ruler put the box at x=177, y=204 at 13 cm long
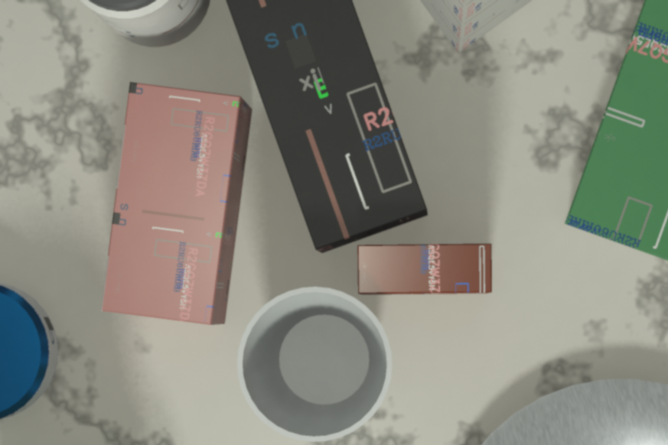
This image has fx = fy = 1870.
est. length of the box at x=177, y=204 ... 13 cm
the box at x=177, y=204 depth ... 105 cm
